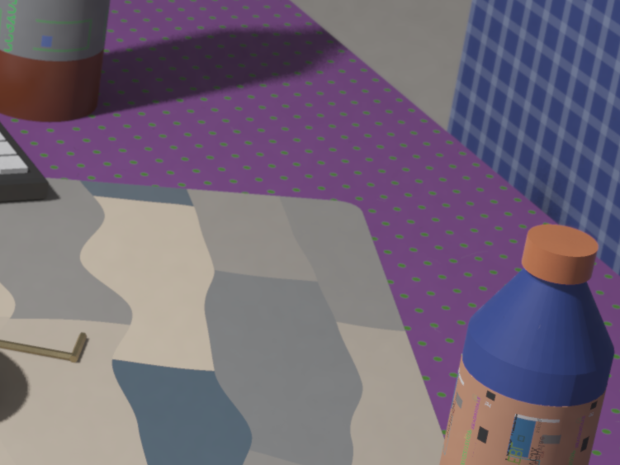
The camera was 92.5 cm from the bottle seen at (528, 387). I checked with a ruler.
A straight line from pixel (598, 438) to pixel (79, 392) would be 24.4 cm long.
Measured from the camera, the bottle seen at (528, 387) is 92.5 cm away.
